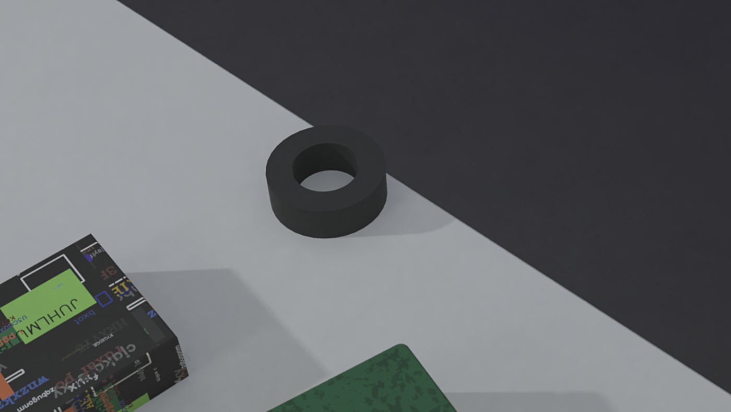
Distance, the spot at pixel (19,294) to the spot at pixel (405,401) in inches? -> 6.9 inches
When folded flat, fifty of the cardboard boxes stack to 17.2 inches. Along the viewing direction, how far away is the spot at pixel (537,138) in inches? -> 70.3 inches
